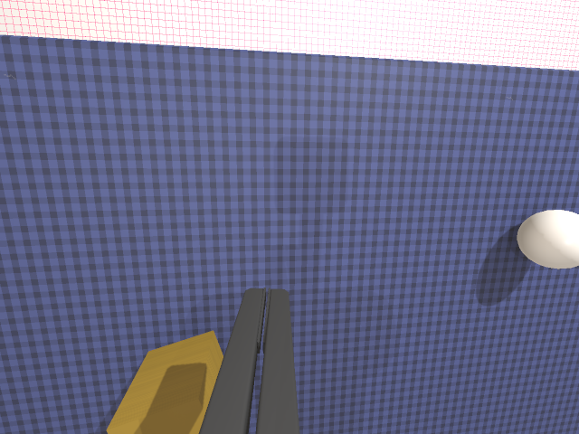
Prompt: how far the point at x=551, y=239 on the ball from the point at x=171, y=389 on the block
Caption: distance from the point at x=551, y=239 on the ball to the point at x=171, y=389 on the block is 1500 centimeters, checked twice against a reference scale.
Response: It looks closer to 24.2 centimeters, so I'd double-check that 1500 centimeters.

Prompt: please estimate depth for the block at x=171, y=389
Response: 14.4 centimeters

